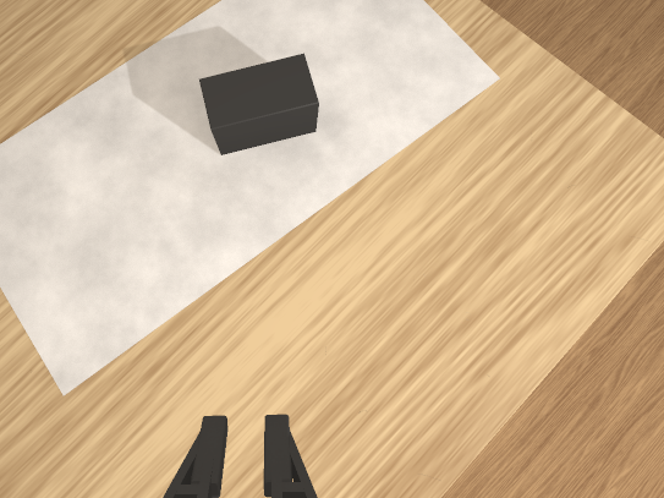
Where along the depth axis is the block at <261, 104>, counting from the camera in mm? 365 mm
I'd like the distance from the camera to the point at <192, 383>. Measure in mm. 366 mm
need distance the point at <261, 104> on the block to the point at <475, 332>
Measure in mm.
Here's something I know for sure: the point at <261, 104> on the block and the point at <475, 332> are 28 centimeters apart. 280 mm
